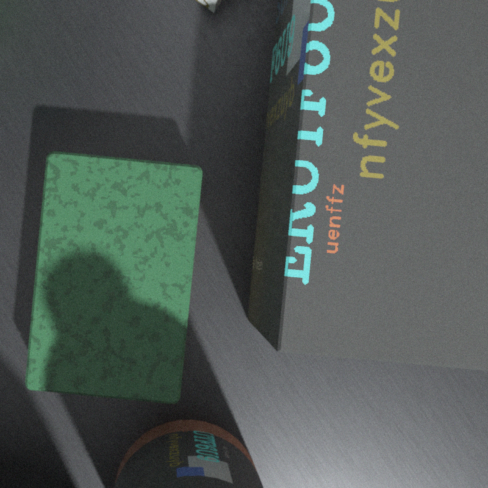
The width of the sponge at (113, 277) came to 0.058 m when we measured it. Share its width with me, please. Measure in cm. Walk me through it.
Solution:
Actual span: about 5.8 cm (your figure)
There's nothing to calculate: the width is 5.8 cm.
